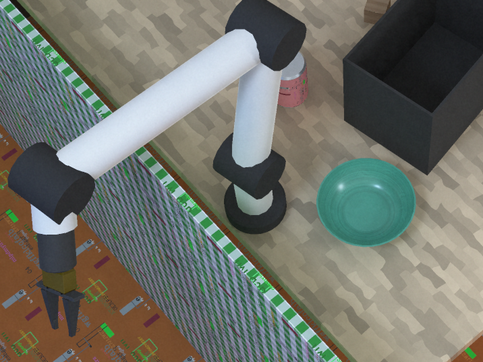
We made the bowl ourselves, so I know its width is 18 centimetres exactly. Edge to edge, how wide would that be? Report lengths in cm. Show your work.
True span ~ 18.0 cm (given)
There's nothing to calculate: the width is 18.0 cm.
